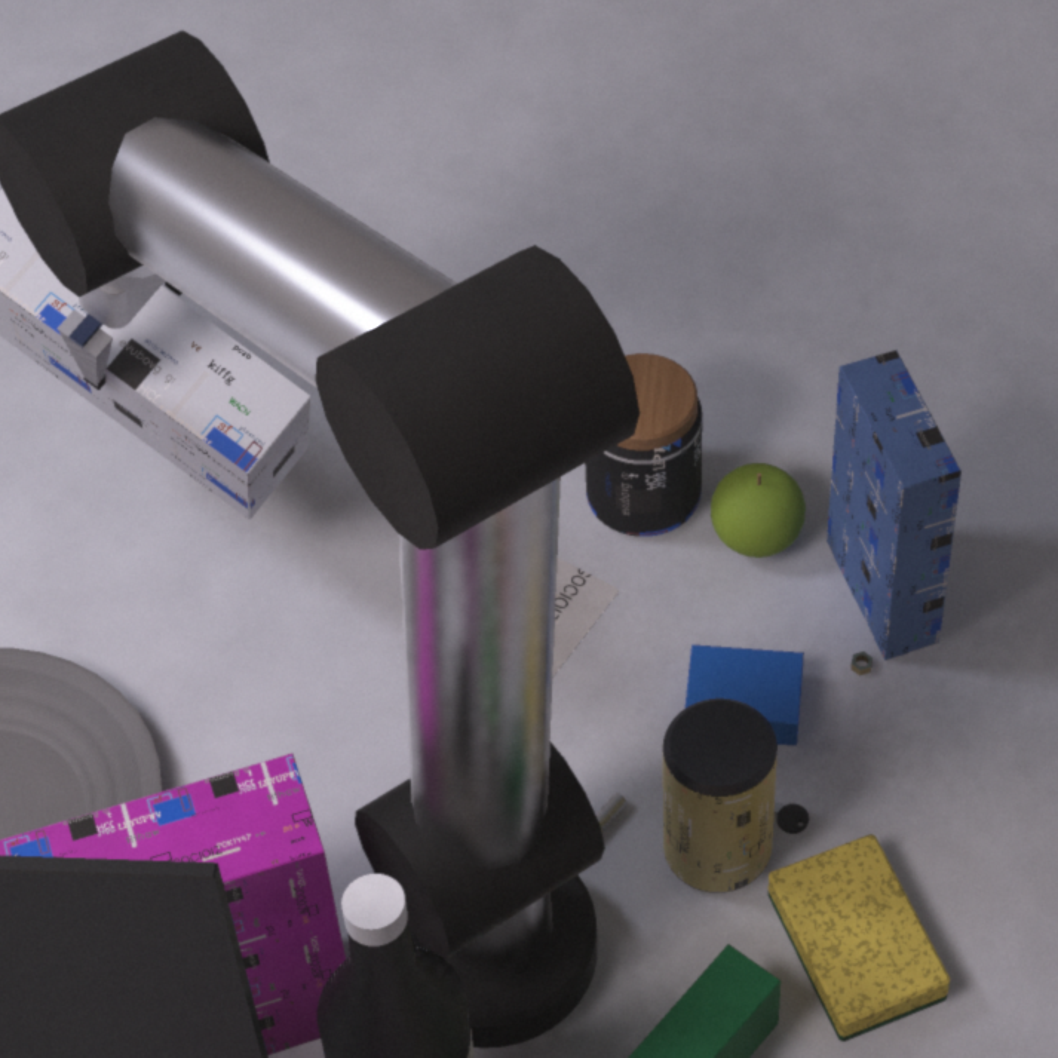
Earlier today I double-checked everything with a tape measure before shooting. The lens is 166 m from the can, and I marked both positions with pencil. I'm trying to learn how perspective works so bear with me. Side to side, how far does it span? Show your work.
166 m can't be right, so I'll go by the picture.
Depth ≈ 166.2 cm
Endpoints: (664, 796), (773, 796)
Span in the image = 773 - 664 = 109 px
Focal length ≈ 2880 px
Real span = depth · span in the image / focal length = 166.2 · 109 / 2880 = 6.3 cm
